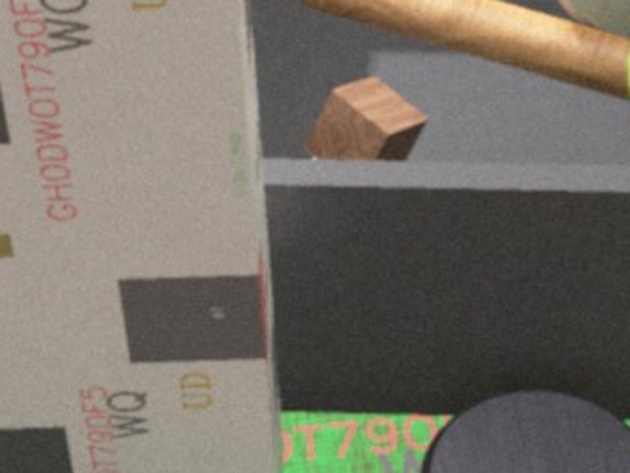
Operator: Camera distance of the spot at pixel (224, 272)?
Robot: 601 mm
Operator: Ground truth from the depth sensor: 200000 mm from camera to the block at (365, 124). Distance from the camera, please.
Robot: Roughly 739 mm. The 200000 mm figure must have the wrong number or unit.
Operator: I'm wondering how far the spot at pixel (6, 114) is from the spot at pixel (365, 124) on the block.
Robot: 212 mm
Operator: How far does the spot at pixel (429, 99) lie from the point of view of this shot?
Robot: 883 mm
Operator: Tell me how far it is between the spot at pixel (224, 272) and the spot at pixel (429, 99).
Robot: 301 mm
